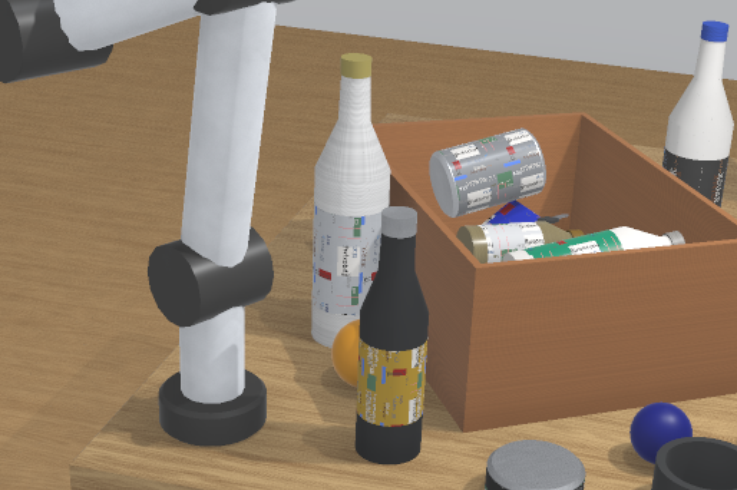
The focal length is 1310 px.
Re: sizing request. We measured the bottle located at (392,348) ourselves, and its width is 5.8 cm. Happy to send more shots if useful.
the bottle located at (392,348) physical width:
5.8 cm
